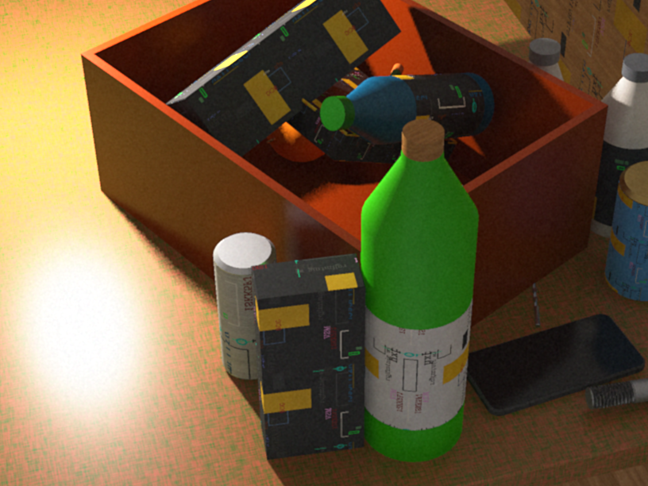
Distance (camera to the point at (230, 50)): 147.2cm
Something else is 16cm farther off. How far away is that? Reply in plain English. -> That comes to 163.2cm.
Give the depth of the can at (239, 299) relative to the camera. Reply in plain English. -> The depth is 118cm.
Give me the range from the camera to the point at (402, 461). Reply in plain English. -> Depth: 117.7cm.
